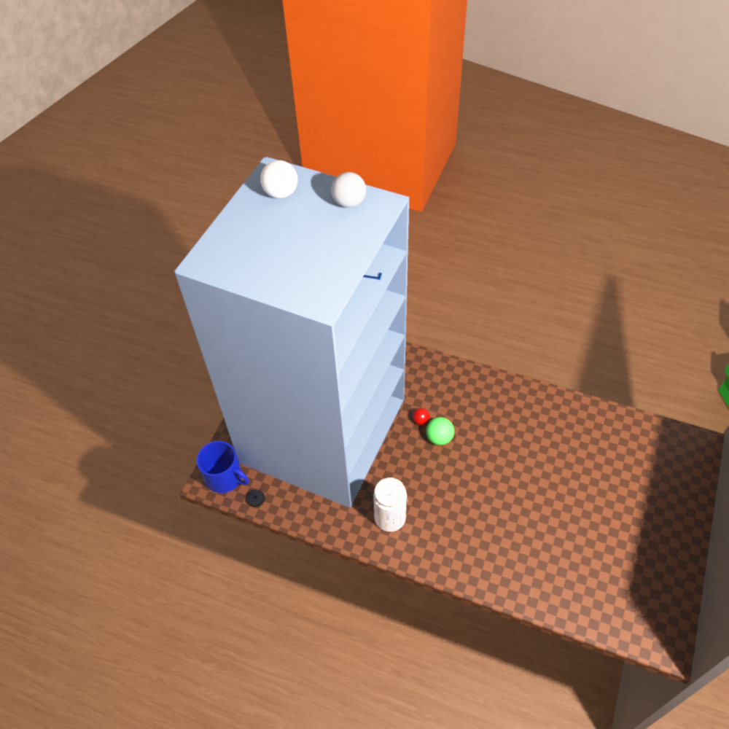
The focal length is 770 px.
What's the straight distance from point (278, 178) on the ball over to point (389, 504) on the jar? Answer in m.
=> 0.72 m
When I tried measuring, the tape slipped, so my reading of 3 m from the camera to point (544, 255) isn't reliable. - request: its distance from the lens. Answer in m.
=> 3.22 m
